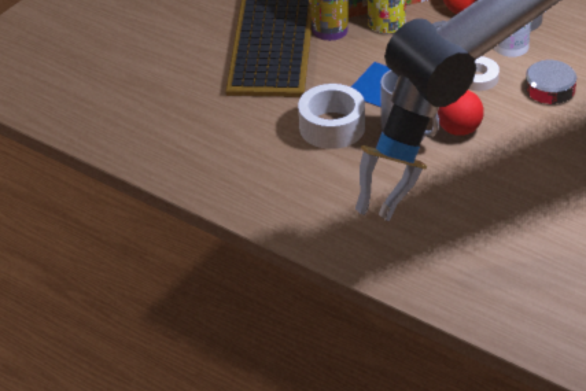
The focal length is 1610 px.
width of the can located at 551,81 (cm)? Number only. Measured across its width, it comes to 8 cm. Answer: 8
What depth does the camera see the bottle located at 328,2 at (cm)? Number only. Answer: 270
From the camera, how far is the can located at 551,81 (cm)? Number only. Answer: 262
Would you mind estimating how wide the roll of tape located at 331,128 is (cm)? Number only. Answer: 10
